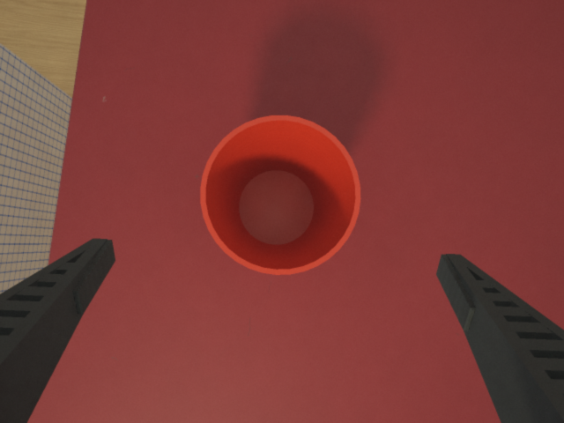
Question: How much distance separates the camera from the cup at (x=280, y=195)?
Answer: 0.343 metres

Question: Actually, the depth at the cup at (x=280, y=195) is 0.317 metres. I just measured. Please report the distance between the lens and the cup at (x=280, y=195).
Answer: 0.317 metres

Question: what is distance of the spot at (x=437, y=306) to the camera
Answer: 0.319 metres

